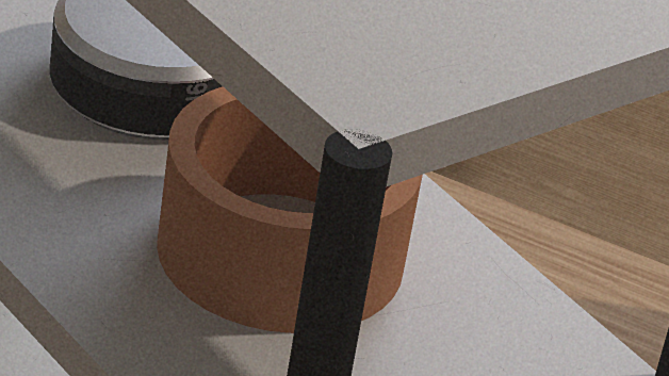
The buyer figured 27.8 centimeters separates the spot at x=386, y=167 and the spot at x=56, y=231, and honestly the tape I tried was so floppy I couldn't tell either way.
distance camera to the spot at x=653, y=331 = 120.7 centimeters
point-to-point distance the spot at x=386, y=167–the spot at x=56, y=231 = 25.6 centimeters
